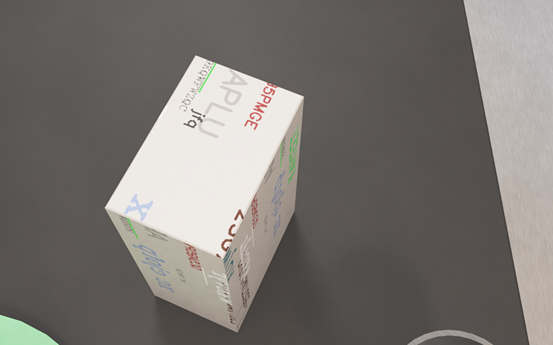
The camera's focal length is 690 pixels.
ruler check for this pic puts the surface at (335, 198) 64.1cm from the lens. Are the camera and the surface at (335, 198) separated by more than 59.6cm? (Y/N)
Y
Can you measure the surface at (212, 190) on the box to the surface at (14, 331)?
about 25.6cm
